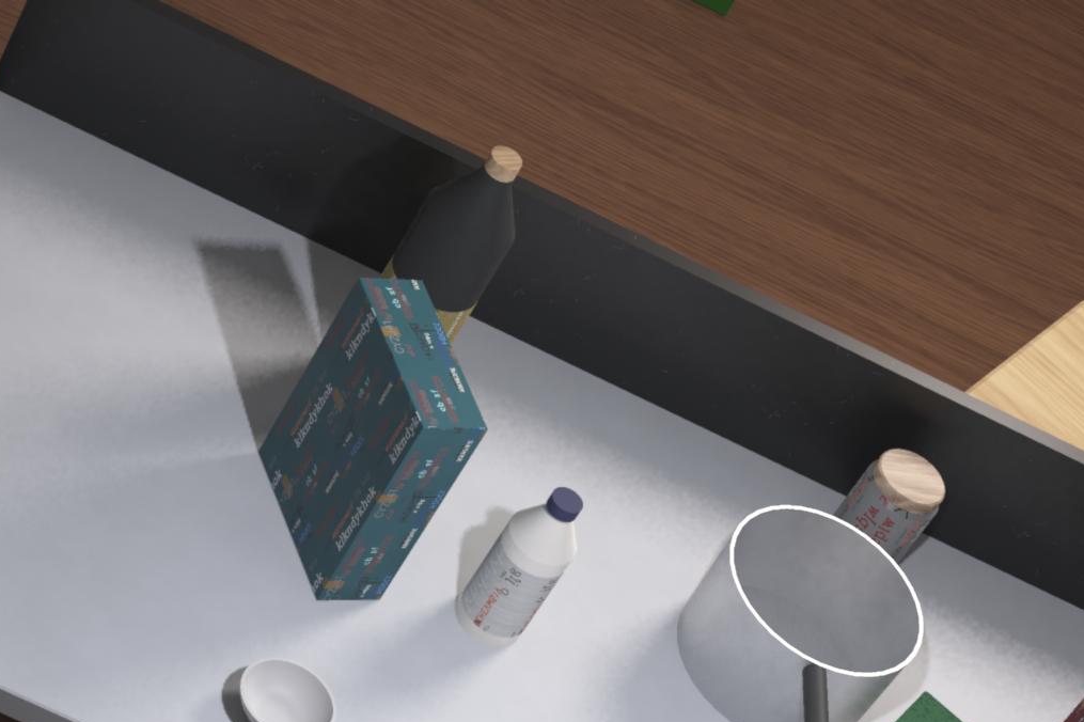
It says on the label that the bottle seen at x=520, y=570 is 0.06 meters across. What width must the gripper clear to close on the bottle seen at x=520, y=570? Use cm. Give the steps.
Real span ≈ 6.0 cm (from the question)
No estimate is needed, so the answer is 6.0 cm.
